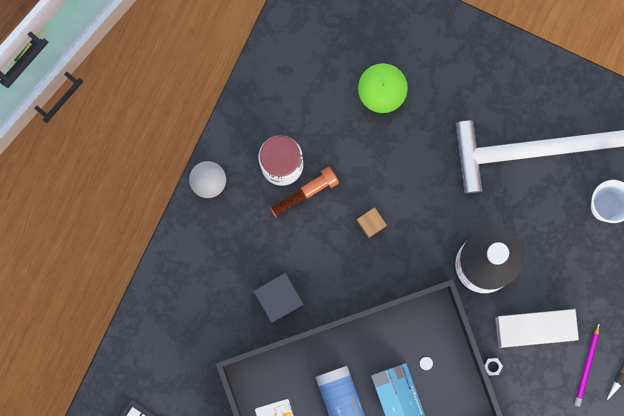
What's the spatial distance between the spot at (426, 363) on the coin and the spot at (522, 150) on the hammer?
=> 0.36 m
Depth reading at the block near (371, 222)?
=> 3.2 m
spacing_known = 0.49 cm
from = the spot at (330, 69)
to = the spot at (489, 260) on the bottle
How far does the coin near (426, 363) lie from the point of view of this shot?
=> 3.21 m
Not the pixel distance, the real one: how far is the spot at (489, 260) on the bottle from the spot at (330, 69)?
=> I think there's been a mix-up: it looks like 0.49 m, not 0.49 cm.
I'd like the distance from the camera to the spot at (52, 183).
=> 4.02 m
